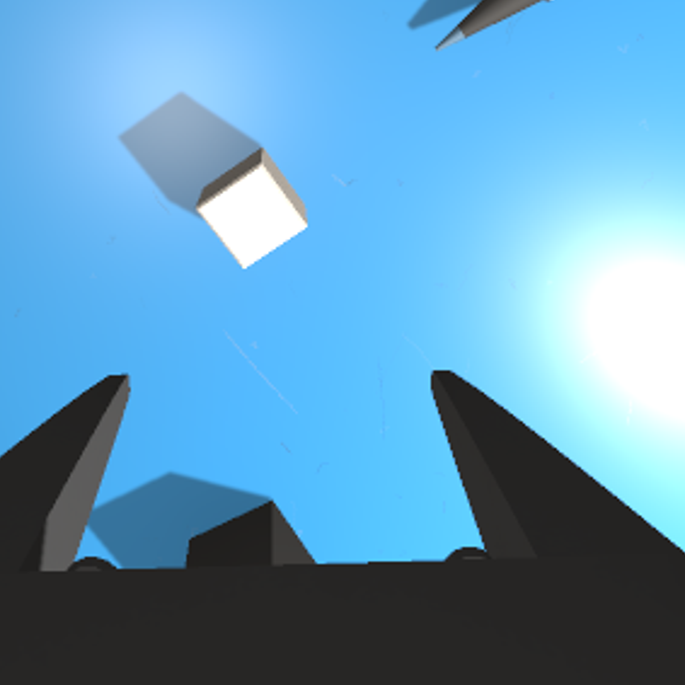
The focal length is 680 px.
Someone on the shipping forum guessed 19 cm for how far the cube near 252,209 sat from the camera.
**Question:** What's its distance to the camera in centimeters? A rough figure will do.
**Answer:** About 21 cm.

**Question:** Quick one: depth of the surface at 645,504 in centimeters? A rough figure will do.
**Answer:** About 32 cm.

